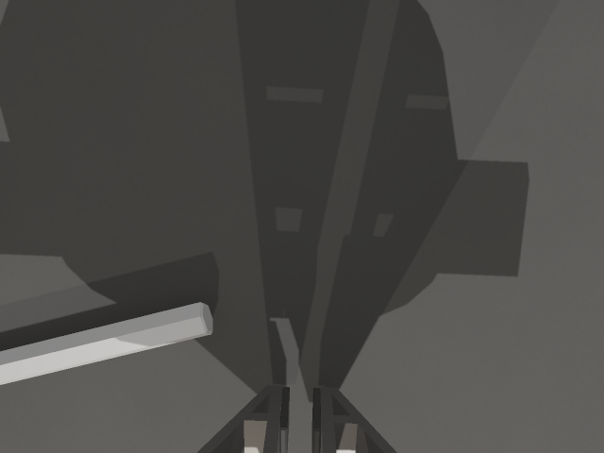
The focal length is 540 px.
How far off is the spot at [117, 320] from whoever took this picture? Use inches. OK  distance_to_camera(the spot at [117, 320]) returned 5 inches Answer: 5 inches.
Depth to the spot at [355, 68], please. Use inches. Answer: 4 inches.
